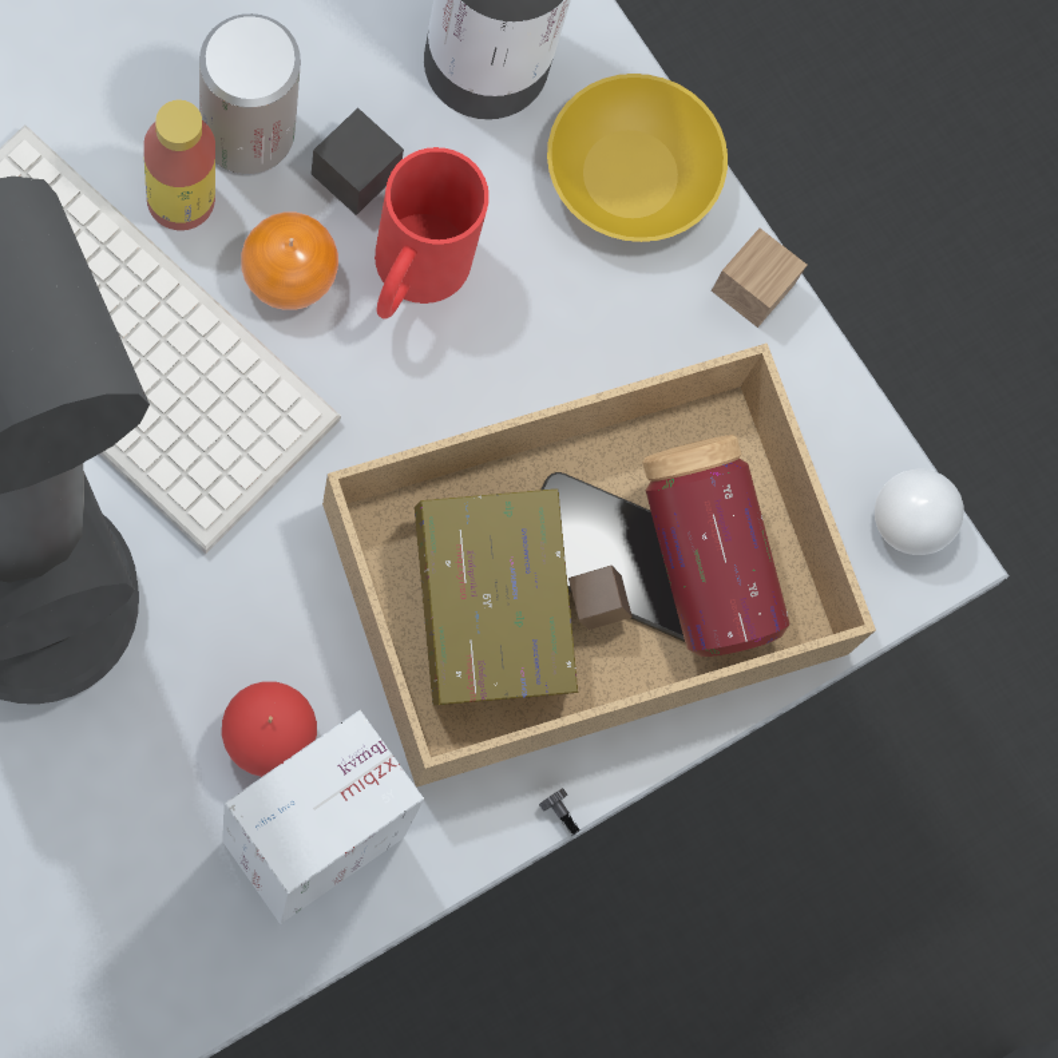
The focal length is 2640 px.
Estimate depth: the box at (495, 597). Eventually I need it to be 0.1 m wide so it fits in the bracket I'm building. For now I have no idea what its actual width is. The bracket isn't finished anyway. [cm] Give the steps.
Physical span ≈ 9.3 cm
Edges: (423, 603), (568, 590)
Apparent span = √((568 − 423)² + (603 − 590)²) = 146 px
Distance = focal length × physical span / apparent span = 2640 × 9.3 / 146 = 168.2 cm
